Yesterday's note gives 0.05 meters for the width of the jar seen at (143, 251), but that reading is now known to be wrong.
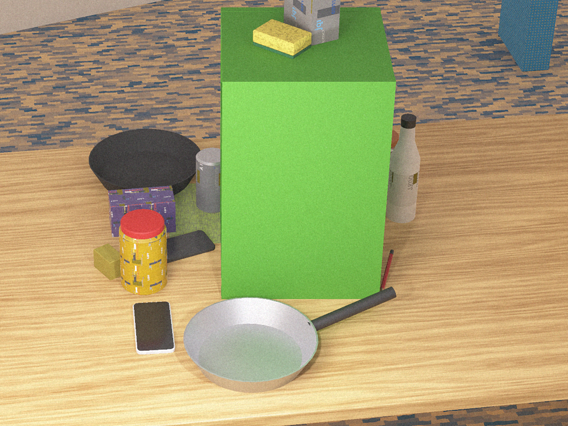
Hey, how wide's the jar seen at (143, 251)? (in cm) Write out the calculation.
Depth ~ 279.5 cm
Edge pixels: (119, 252), (166, 251)
Span in the image = sqrt((166 - 119)**2 + (252 - 251)**2) = 47 px
Focal length ~ 1500 px
True span = depth * span in the image / focal length = 279.5 * 47 / 1500 = 8.8 cm
